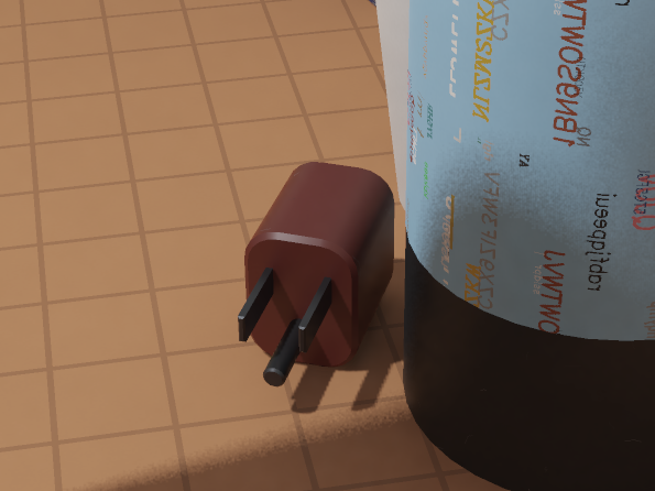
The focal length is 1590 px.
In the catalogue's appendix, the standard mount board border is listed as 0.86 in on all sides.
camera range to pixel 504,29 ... 10.2 in
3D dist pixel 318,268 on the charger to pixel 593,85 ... 3.5 in
